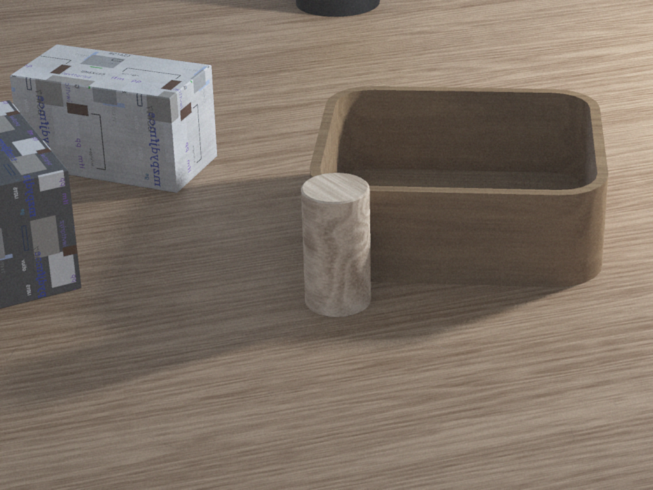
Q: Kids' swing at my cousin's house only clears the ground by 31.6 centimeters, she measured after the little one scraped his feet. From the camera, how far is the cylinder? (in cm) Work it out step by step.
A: Real size ≈ 3.9 cm
Edges: (303, 245), (369, 244)
Size in pixels = √((369 - 303)² + (245 - 244)²) = 66 px
Focal length ≈ 1580 px
Distance = focal length · real size / size in pixels = 1580 · 3.9 / 66 = 93.4 cm
